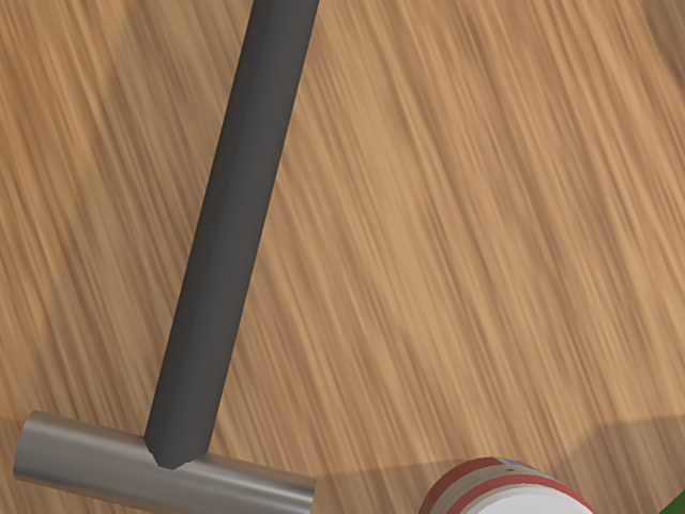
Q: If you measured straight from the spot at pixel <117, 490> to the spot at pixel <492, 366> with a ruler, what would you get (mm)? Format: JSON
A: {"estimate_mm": 150}
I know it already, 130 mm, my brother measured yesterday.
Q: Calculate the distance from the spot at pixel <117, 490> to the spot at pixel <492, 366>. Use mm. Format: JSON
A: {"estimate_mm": 130}
